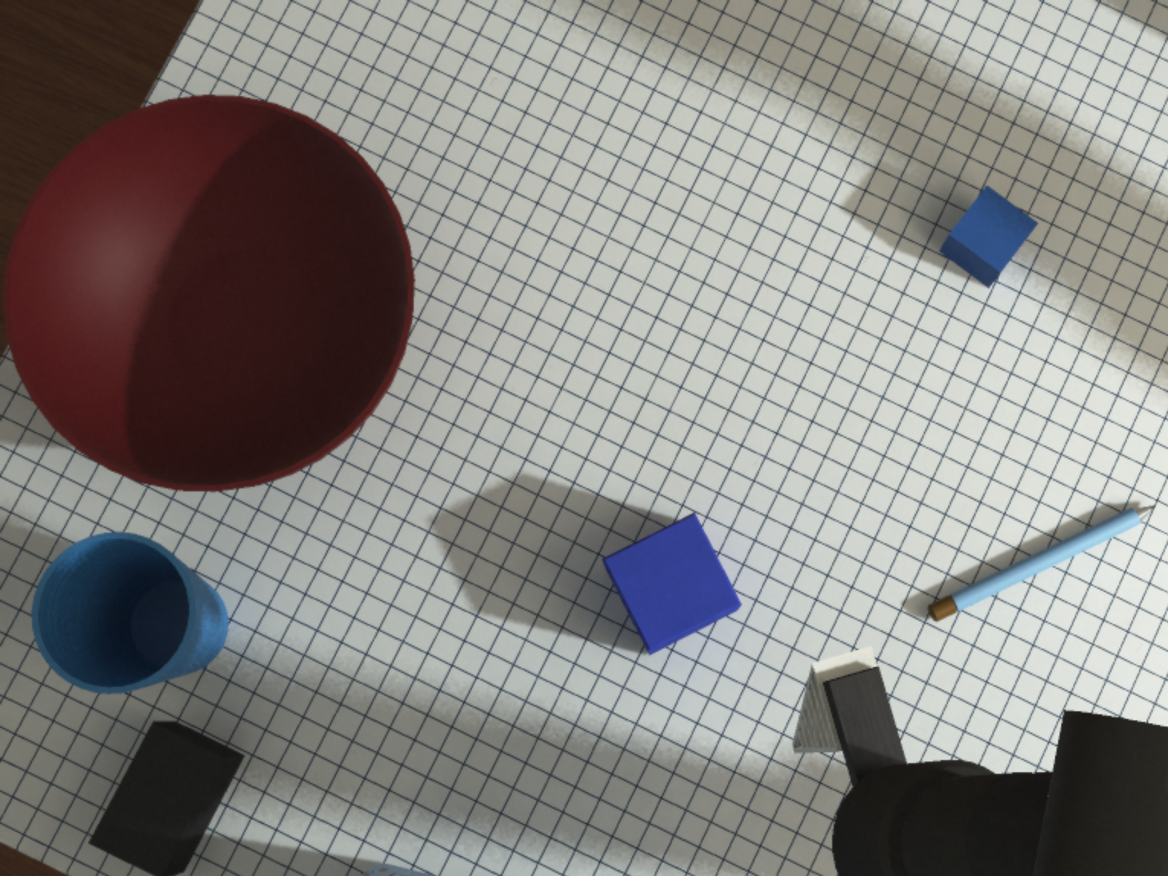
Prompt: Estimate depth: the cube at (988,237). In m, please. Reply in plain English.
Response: Relative to the camera, the cube at (988,237) sits at a depth of 0.901 meters.

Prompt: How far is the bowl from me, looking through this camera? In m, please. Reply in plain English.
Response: In camera coordinates, the bowl has a depth of 0.909 meters.

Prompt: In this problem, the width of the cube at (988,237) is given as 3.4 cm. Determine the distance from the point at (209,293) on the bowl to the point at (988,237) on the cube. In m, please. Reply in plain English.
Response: The straight-line distance between the point at (209,293) on the bowl and the point at (988,237) on the cube is 0.417 meters.

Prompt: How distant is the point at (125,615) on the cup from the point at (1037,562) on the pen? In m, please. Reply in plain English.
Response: The Euclidean distance from the point at (1037,562) on the pen to the point at (125,615) on the cup measures 0.477 meters.

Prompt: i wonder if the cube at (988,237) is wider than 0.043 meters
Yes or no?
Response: No.

